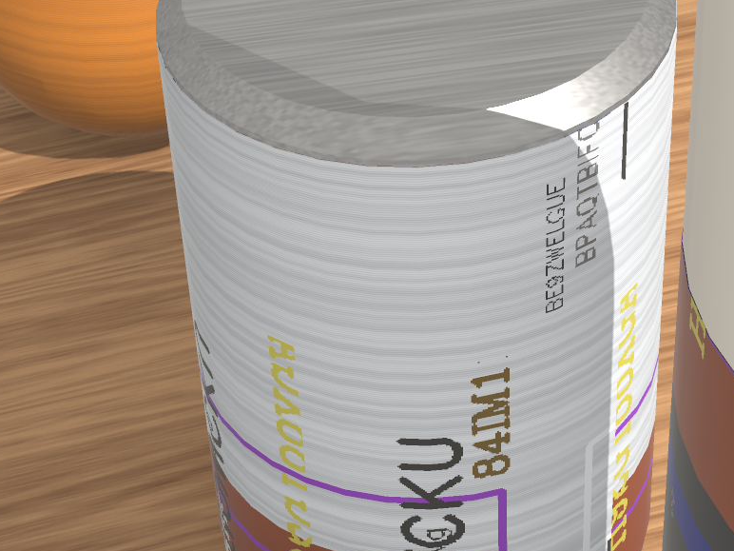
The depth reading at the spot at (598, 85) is 29 centimeters.
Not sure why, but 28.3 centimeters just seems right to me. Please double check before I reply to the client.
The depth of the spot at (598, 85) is 29 centimeters.
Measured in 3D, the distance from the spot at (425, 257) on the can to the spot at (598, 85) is 3.2 centimeters.
